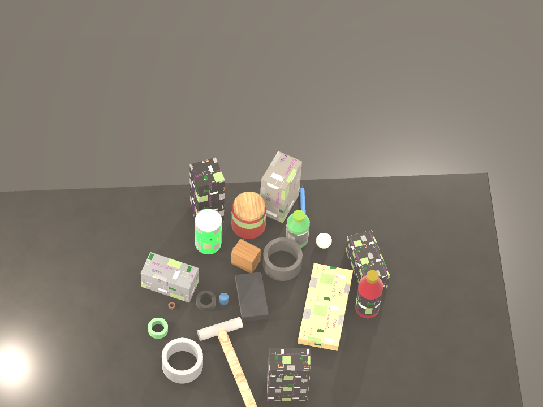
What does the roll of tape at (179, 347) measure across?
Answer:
around 0.3 feet
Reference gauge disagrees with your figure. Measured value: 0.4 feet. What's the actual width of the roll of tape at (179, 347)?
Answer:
0.4 feet
